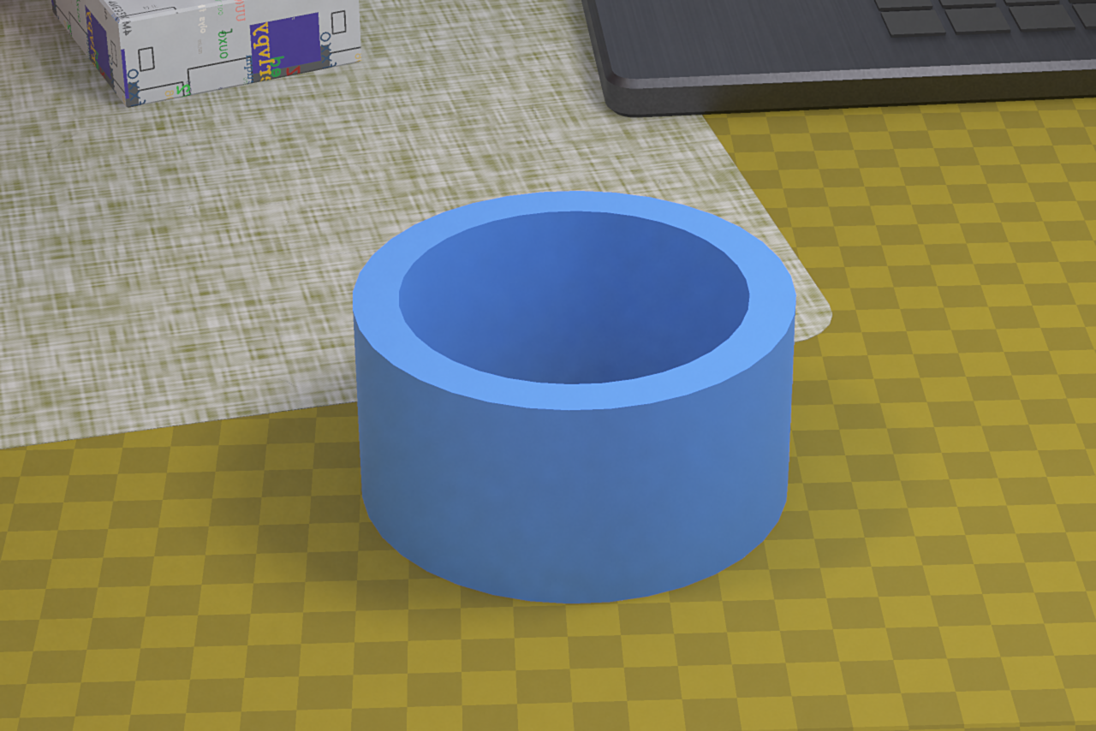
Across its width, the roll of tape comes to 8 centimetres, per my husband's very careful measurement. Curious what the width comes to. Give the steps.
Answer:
True span = 8.0 cm (given)
So the width is 8.0 cm.
